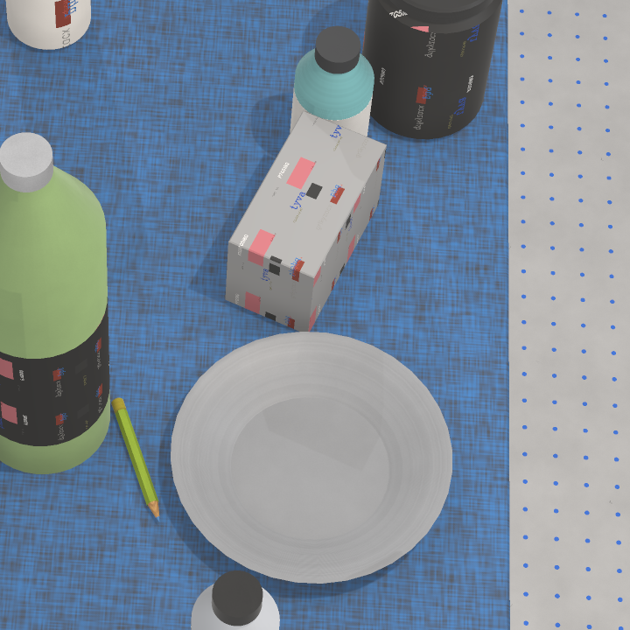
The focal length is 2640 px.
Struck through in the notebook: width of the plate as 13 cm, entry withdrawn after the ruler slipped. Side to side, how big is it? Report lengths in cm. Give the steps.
Distance ≈ 171.0 cm
Opposite edges: (171, 457), (451, 457)
Apparent size = 451 - 171 = 280 px
Physical size = distance * apparent size / focal length = 171.0 * 280 / 2640 = 18.1 cm
